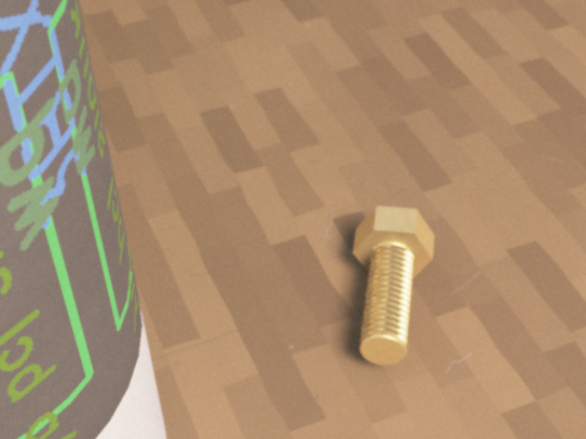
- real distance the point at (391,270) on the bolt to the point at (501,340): 2.9 centimetres
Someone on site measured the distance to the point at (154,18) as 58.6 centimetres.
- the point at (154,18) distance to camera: 58.6 centimetres
